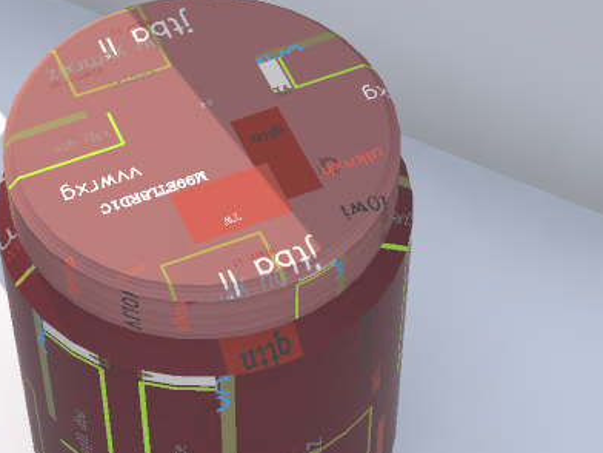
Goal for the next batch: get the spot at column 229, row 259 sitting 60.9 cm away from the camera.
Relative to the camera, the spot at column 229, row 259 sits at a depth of 36.3 cm.
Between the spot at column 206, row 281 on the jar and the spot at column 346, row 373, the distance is 4.2 cm.
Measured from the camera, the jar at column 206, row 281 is 36 cm away.
